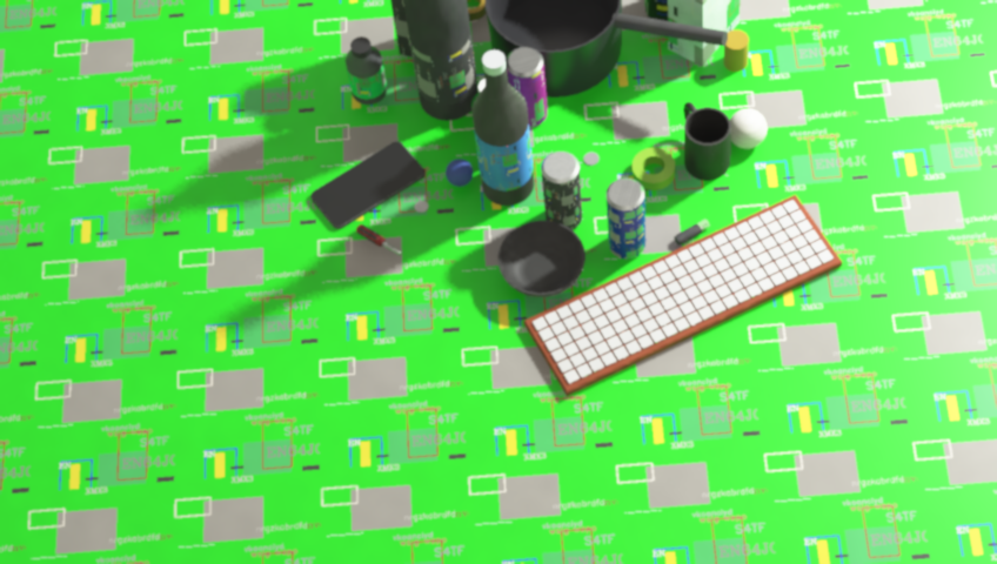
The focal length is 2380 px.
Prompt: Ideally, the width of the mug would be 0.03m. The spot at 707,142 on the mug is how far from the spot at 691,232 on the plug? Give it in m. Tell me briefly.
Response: That's roughly 0.16m.

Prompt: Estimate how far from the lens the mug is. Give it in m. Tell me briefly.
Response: I'd estimate 3.45m.

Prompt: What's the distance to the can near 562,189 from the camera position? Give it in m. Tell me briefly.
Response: The can near 562,189 sits about 3.29m away.

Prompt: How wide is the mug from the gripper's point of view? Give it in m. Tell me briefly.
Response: Probably around 0.06m.

